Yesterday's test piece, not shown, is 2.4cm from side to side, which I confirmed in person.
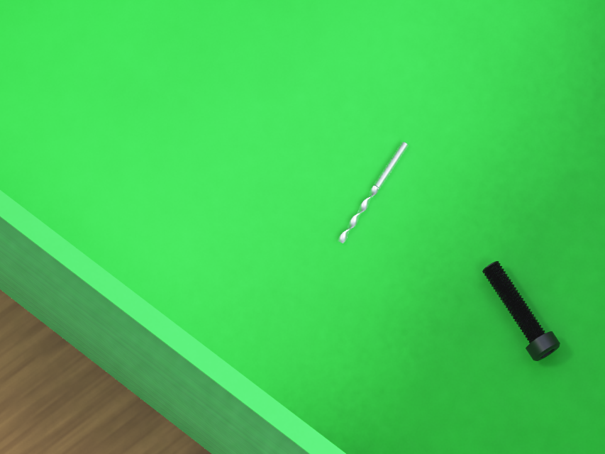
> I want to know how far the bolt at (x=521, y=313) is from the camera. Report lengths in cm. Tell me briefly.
It's about 74.3cm away.
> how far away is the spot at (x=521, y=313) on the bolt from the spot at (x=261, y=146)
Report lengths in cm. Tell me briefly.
I'd say 12.7cm.
